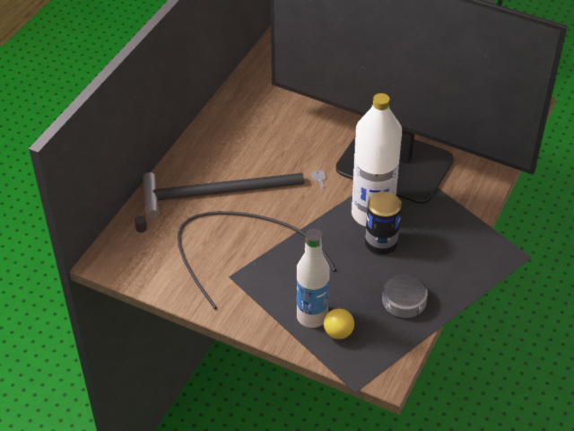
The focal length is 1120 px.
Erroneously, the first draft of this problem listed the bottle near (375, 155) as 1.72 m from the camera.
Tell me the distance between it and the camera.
2.15 m
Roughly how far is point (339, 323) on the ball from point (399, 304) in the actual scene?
0.13 m
